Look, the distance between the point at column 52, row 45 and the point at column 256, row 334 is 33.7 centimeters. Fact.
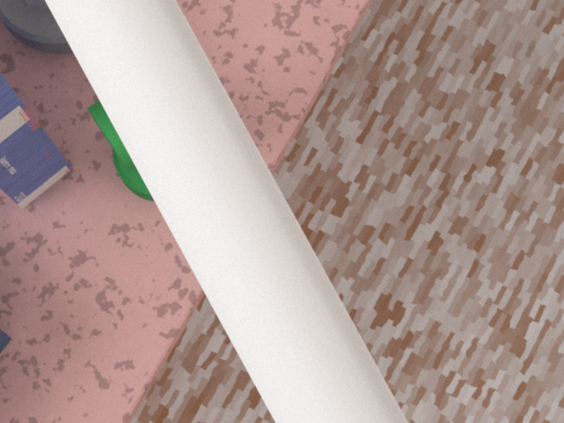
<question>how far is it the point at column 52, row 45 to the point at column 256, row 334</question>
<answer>33.7 centimeters</answer>
